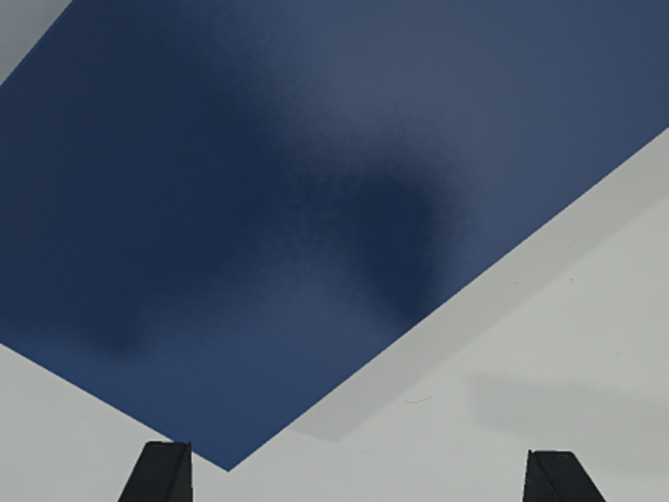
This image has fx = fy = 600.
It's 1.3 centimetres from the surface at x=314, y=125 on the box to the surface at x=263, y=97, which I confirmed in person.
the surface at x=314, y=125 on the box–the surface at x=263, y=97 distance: 1.3 centimetres.
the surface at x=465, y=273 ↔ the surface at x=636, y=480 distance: 16.9 centimetres.
